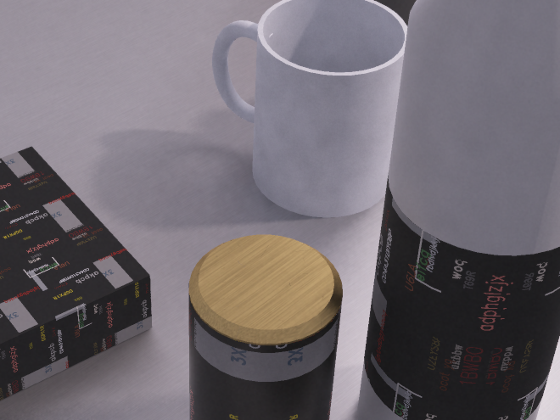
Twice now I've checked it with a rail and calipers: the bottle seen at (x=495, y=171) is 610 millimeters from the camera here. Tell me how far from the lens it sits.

610 millimeters.

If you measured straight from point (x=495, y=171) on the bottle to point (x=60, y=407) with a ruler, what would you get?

357 millimeters.

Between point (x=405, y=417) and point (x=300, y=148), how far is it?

256 millimeters.

